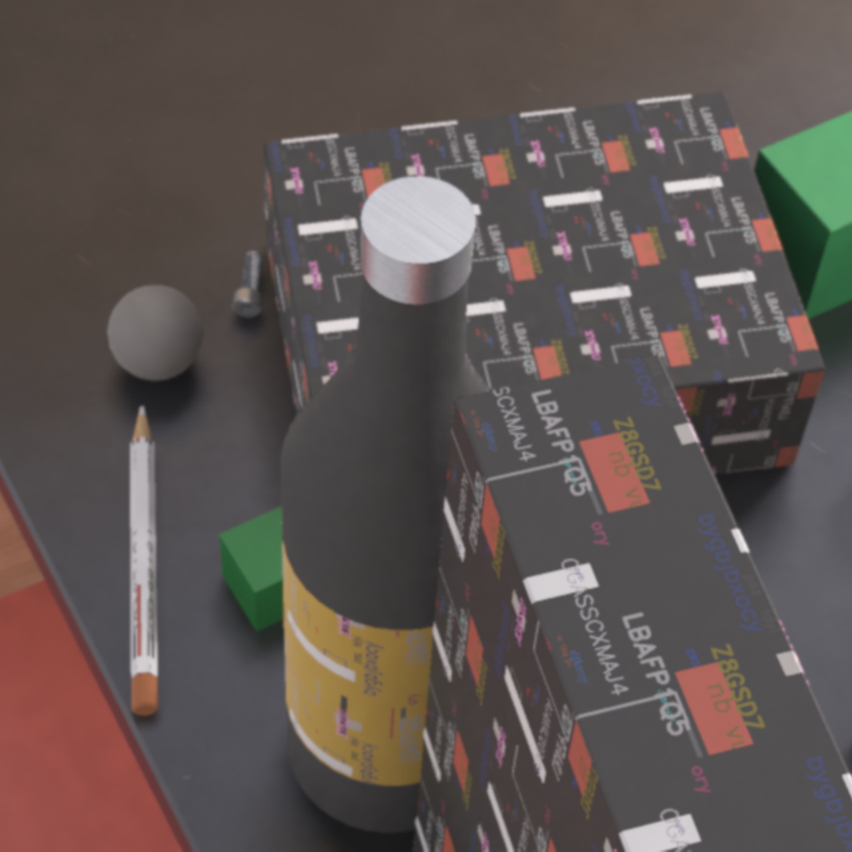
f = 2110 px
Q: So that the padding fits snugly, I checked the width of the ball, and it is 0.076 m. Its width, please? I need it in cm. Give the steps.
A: True span ≈ 7.6 cm (given)
Answer: 7.6 cm
